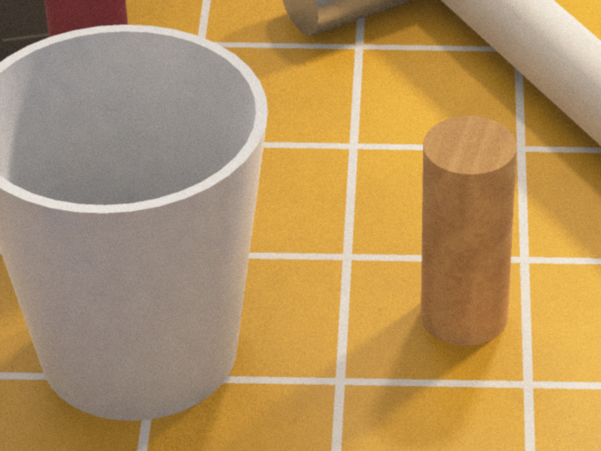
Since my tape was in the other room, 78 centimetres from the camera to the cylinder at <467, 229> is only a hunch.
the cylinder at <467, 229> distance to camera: 62 centimetres
